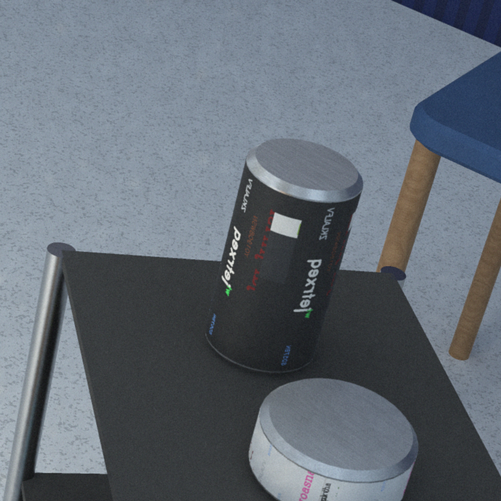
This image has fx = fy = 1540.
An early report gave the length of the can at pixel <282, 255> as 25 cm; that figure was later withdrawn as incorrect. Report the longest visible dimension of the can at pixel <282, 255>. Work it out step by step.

Depth ≈ 86.8 cm
Endpoints: (254, 372), (312, 142)
Span in pixels = √((312 − 254)² + (372 − 142)²) = 237 px
Real span = depth × span in pixels / focal length = 86.8 × 237 / 1540 = 13.4 cm
